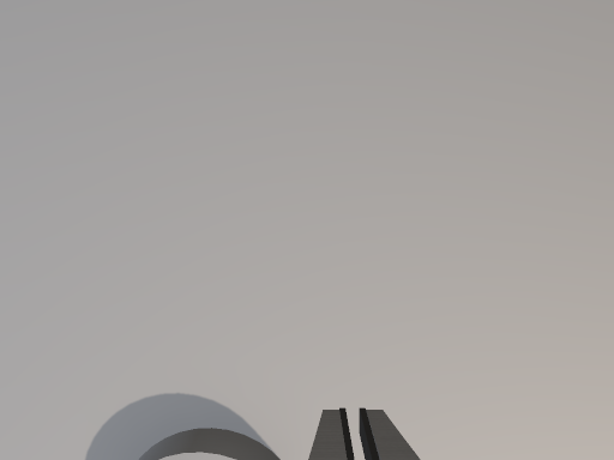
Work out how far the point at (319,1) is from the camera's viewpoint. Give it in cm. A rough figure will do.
About 24 centimetres

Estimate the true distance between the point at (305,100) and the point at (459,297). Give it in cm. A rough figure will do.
About 13 centimetres

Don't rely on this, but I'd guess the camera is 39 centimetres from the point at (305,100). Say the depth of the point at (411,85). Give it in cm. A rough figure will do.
About 24 centimetres

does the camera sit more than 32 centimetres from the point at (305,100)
No

